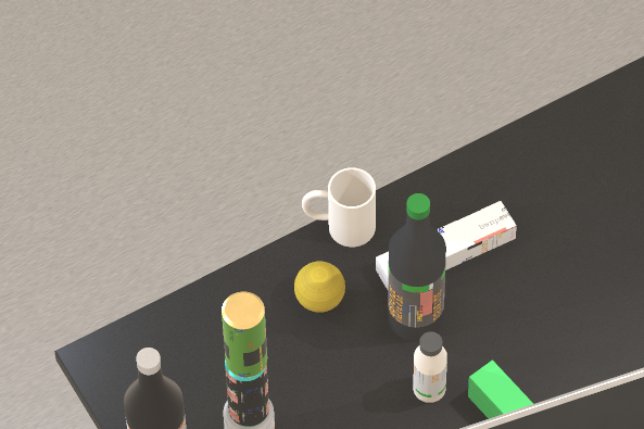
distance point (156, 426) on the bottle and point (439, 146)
~148 centimeters
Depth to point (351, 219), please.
~444 centimeters
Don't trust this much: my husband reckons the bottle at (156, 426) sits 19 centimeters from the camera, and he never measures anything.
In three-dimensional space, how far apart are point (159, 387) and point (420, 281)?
~40 centimeters
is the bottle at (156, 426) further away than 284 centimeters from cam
yes
